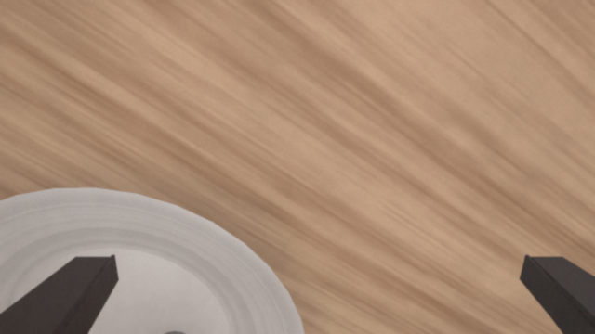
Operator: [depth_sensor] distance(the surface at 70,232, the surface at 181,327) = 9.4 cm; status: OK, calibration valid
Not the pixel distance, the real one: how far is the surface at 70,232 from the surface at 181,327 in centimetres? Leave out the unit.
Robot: 9.4
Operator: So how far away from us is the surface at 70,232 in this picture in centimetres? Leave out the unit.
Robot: 24.8
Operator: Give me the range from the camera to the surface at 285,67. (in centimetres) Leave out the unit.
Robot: 22.5
